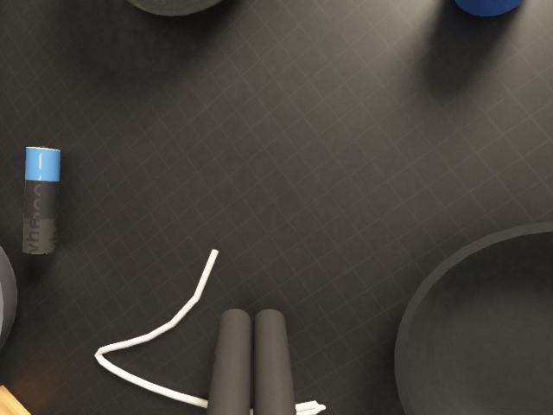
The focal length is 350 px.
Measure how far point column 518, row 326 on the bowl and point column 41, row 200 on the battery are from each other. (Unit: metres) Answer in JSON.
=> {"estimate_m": 0.201}
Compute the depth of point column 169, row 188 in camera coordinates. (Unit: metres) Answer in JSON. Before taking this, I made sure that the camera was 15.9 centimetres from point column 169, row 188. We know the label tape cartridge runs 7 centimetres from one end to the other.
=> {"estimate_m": 0.159}
